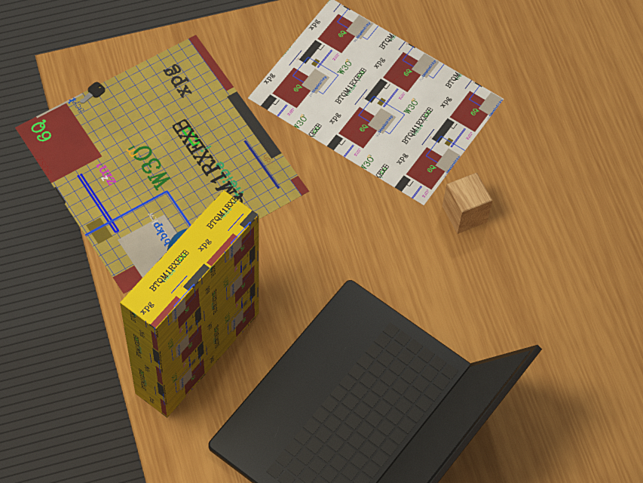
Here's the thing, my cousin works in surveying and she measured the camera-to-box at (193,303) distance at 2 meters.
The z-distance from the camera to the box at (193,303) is 2 meters.
